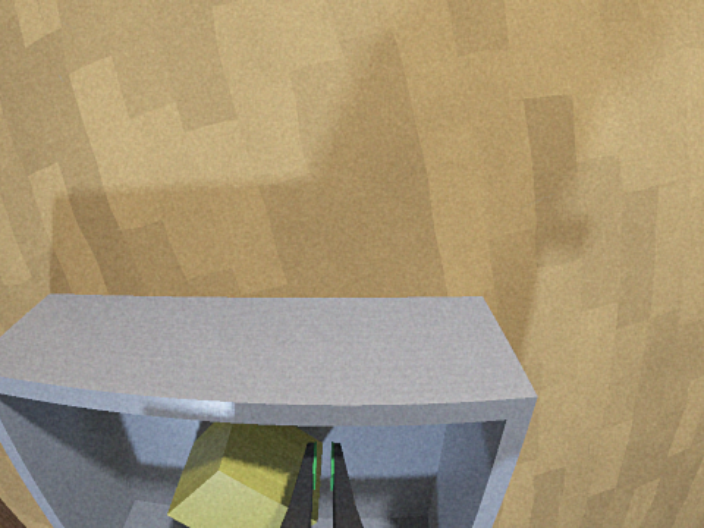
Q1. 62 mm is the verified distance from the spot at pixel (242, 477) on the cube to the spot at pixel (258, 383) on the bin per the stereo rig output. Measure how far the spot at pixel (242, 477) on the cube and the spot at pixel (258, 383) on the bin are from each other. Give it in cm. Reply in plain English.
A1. The stated value is 6.2 cm.

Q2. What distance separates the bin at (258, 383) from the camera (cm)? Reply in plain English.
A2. The depth is 14 cm.

